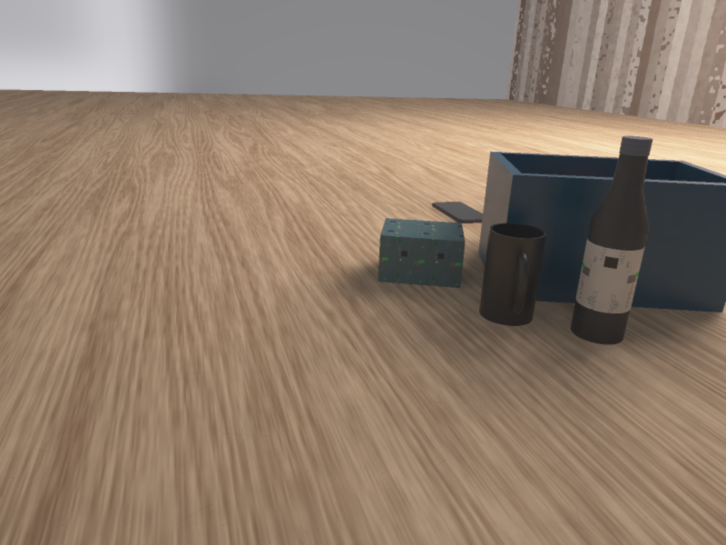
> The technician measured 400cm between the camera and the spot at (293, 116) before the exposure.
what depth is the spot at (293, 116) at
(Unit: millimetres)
4000
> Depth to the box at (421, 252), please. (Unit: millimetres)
996
